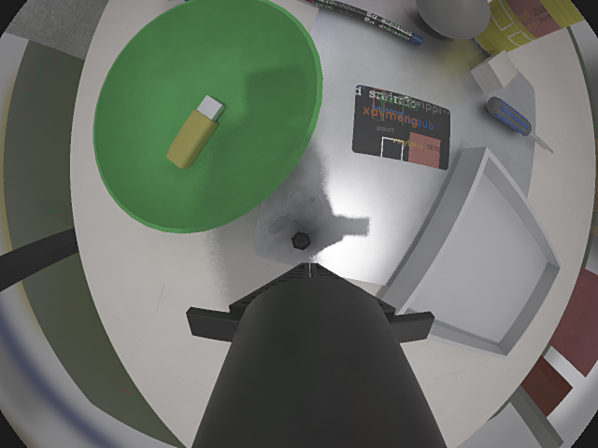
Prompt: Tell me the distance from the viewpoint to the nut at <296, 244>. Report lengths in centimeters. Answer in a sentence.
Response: That's 15.9 cm.

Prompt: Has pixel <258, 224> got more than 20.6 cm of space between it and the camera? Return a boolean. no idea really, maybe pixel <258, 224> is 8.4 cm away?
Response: false

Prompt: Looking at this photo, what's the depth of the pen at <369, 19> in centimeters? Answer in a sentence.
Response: I'd say 11.5 cm.

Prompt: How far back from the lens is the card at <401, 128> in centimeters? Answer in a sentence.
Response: It's about 14.3 cm away.

